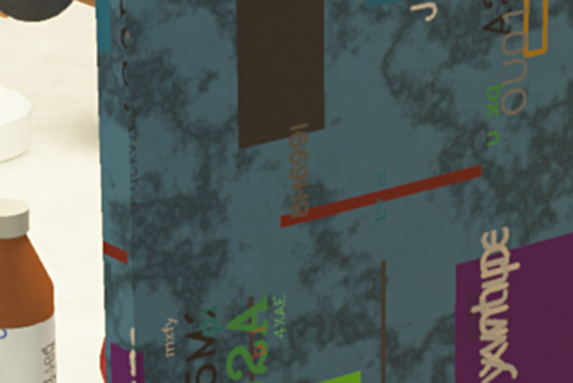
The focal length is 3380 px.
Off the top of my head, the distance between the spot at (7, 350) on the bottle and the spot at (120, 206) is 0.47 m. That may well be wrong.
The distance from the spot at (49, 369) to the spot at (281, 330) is 0.58 m.
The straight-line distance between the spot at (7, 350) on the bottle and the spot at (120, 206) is 0.61 m.
